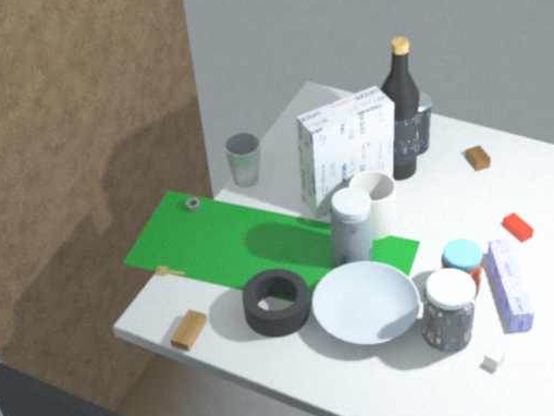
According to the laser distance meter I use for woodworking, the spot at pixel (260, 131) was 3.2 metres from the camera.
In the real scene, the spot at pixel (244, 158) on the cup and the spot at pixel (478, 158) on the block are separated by 0.5 metres, point to point.
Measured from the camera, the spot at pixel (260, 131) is 3.2 metres away.
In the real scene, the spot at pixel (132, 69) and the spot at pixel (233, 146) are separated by 0.3 metres, point to point.
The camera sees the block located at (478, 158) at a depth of 1.9 metres.
